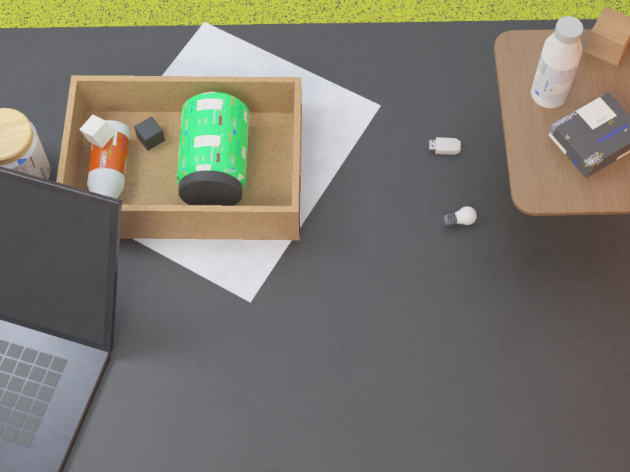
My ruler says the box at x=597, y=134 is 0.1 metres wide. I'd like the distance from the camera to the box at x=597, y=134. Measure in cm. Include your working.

Real size ≈ 10.0 cm, as given
Edges: (564, 153), (629, 115)
Apparent size = √((629 - 564)² + (153 - 115)²) = 75 px
Focal length ≈ 1140 px
Depth = focal length · real size / apparent size = 1140 · 10.0 / 75 = 152.0 cm
